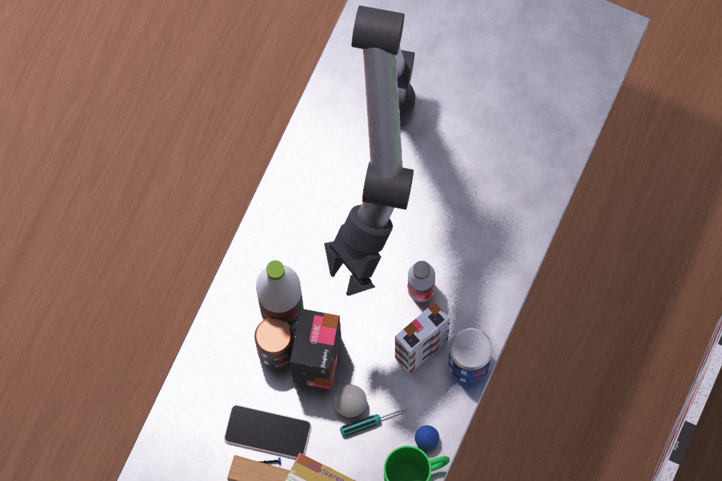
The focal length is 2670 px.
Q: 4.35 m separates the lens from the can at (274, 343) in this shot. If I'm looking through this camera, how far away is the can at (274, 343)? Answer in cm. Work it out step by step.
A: Distance = 435.0 cm, as given
No estimate is needed, so the answer is 435.0 cm.
